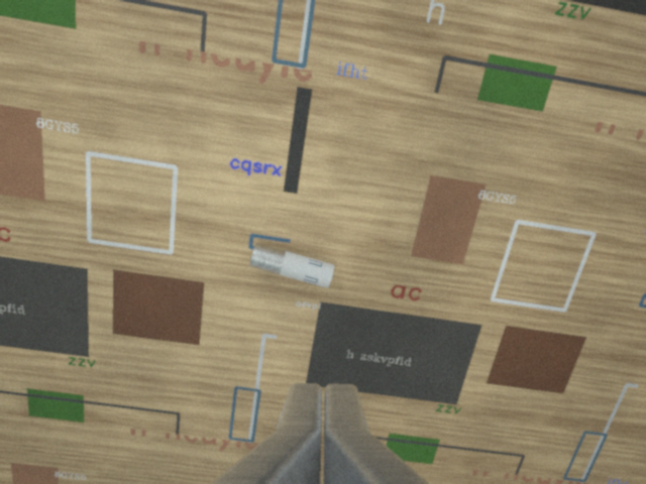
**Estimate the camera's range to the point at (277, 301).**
About 37.1cm.

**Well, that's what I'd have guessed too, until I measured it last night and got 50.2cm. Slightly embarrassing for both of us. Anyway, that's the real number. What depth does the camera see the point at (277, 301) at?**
50.2cm.

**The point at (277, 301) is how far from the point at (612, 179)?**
About 41.5cm.

